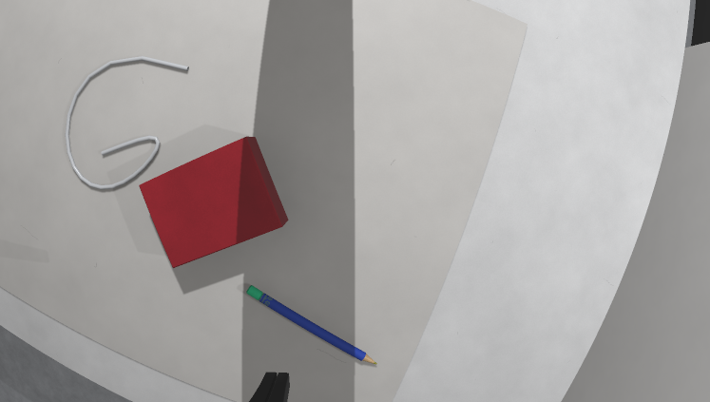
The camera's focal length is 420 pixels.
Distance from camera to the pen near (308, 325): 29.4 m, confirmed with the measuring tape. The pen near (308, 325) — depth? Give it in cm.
It looks closer to 29.4 centimeters, so I'd double-check that 29.4 m.

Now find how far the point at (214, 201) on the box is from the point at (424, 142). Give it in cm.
It comes to 14.7 centimeters.

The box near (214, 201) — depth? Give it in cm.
I'd say 26.2 centimeters.

